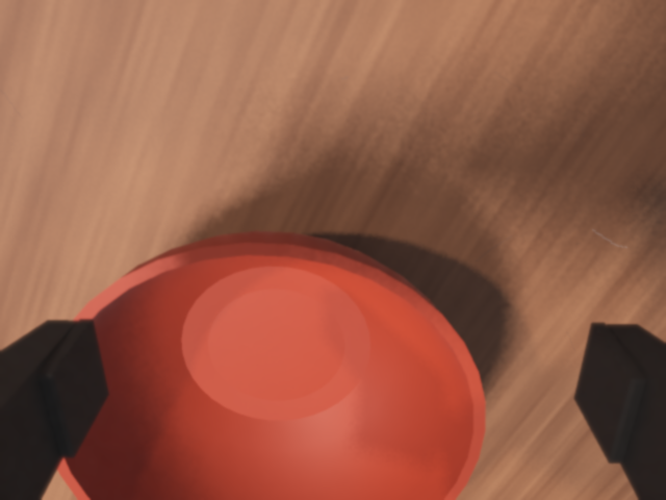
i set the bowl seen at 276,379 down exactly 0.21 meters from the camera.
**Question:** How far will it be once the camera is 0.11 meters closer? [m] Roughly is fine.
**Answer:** That would be 0.1 meters.

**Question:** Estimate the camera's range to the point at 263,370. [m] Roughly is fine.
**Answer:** 0.21 meters.

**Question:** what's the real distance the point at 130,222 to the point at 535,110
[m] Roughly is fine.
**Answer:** Straight line: 0.13 meters.

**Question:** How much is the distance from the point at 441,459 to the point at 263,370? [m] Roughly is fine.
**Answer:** 0.07 meters

